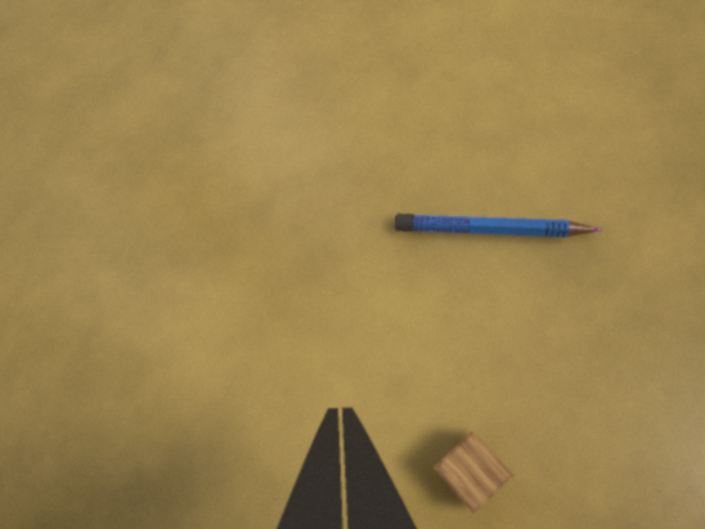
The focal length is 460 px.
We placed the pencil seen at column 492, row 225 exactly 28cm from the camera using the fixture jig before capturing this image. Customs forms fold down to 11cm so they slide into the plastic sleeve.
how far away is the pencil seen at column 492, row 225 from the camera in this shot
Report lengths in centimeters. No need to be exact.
28cm from the camera.

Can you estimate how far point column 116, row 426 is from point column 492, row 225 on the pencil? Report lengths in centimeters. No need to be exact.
It comes to 27cm.

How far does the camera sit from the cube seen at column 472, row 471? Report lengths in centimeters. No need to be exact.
Depth: 22cm.

